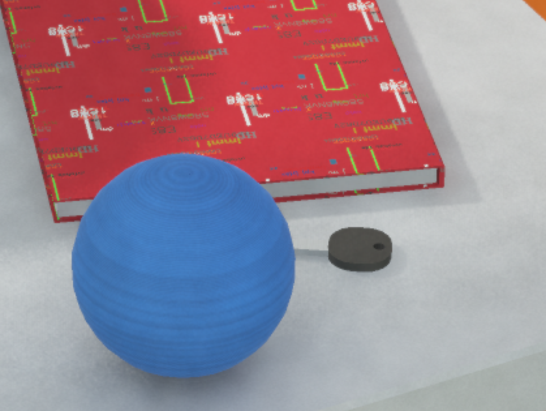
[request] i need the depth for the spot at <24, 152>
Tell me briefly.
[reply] The camera depth at the spot at <24, 152> is 130.6 centimeters.
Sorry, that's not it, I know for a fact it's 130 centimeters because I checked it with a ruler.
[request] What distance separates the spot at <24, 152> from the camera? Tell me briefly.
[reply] The depth of the spot at <24, 152> is 130 centimeters.
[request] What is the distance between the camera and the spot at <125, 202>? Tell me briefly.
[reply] The spot at <125, 202> is at a depth of 115.6 centimeters.
